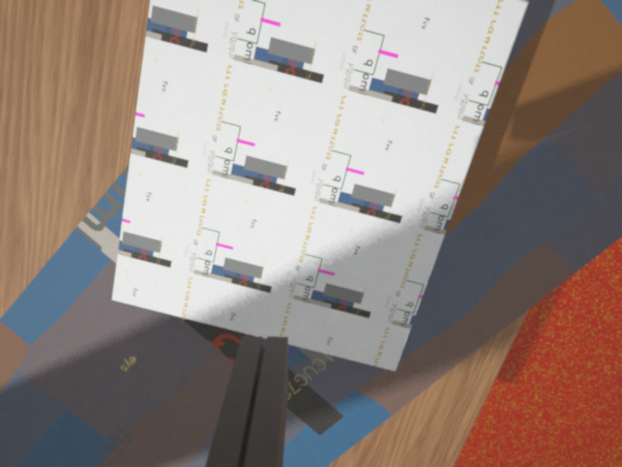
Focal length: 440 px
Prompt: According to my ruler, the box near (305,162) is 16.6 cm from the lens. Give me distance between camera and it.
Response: 16.6 cm

